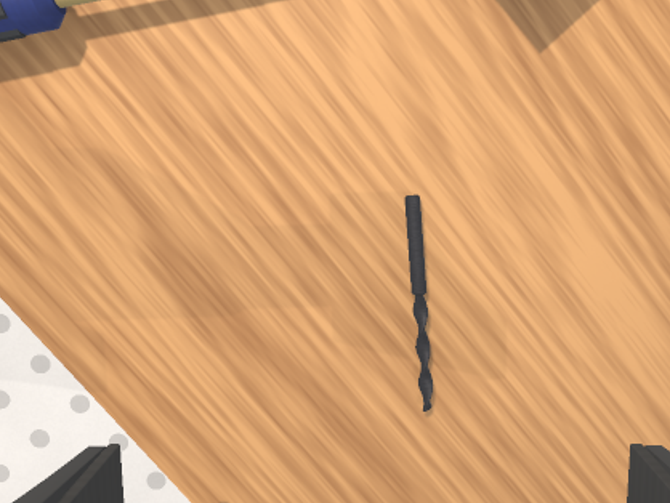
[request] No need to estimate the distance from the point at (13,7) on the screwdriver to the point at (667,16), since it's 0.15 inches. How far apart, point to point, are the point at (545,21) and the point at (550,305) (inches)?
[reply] 3 inches
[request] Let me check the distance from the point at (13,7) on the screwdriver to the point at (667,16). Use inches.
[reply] 0.15 inches can't be right. It looks like about 6.4 inches.
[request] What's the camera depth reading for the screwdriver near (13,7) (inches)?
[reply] 5.1 inches
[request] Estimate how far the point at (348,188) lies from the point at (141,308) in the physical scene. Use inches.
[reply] 2.6 inches
